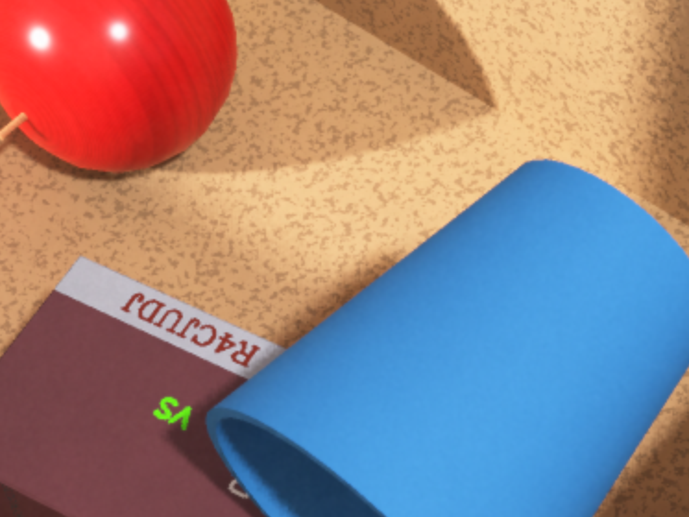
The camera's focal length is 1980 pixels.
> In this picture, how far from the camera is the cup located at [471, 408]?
It's roughly 39.4 cm from the lens.
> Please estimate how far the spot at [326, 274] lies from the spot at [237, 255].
About 2.8 cm apart.
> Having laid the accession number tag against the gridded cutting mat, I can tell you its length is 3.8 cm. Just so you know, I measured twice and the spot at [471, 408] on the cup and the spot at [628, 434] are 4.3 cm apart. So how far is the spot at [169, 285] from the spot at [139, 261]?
It comes to 1.4 cm.
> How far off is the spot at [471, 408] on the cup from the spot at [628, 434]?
It comes to 4.3 cm.
